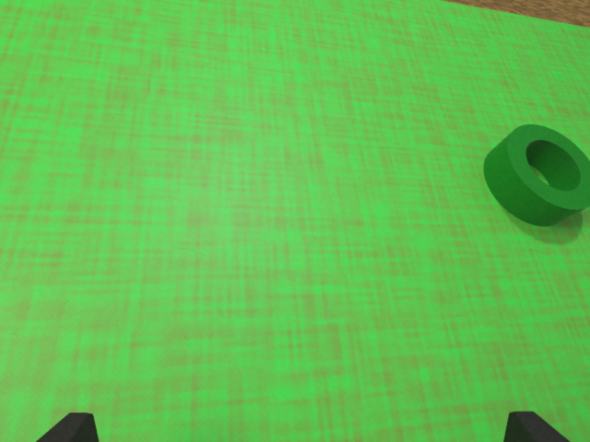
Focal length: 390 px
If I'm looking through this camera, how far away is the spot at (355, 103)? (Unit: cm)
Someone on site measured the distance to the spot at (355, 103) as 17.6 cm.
17.6 centimetres
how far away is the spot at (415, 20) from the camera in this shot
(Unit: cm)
about 21.7 centimetres
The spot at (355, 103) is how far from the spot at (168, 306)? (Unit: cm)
about 11.9 centimetres
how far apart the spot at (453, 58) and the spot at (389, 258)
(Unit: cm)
about 13.2 centimetres
